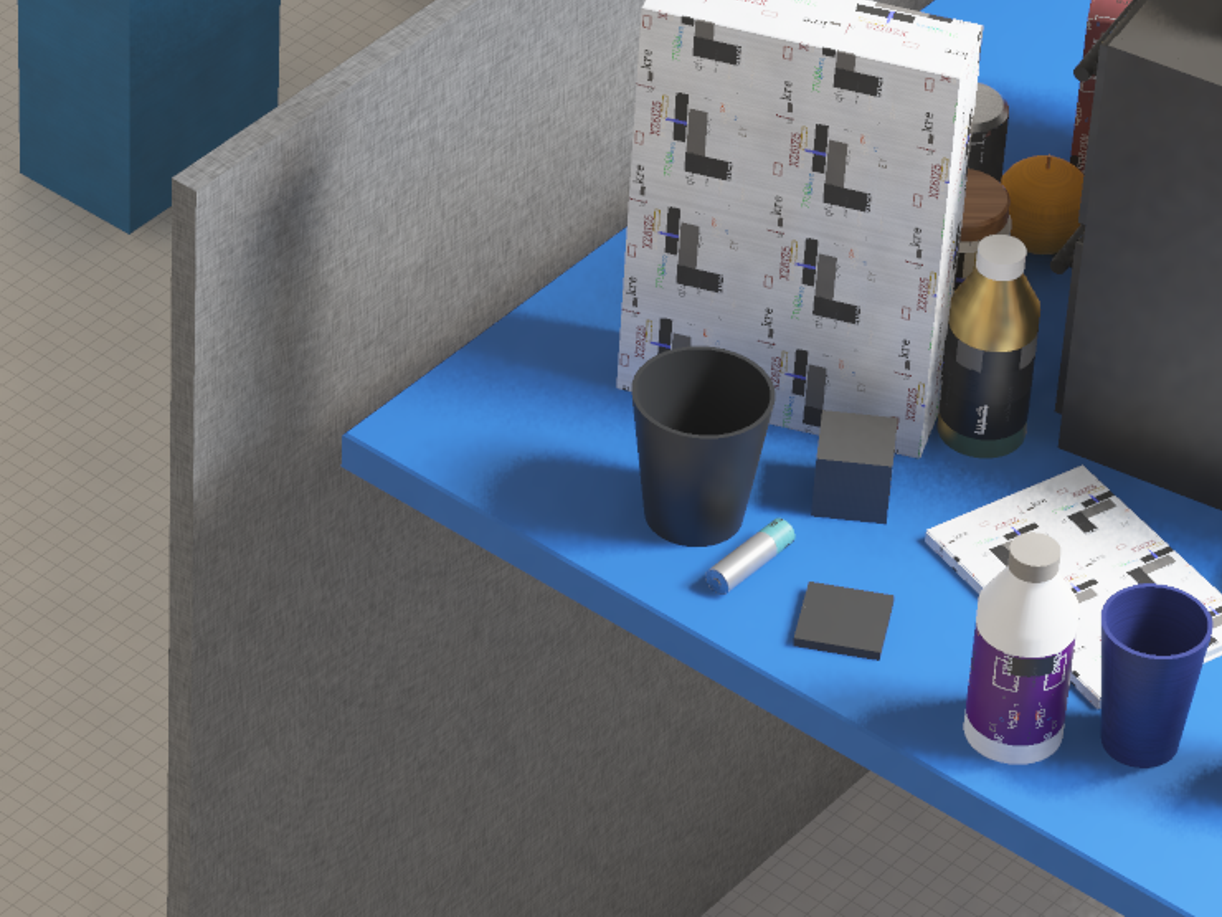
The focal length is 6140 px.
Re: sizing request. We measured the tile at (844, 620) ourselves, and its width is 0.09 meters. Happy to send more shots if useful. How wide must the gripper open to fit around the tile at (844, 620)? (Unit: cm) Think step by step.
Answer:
Actual size = 9.0 cm (your figure)
Answer: 9.0 cm
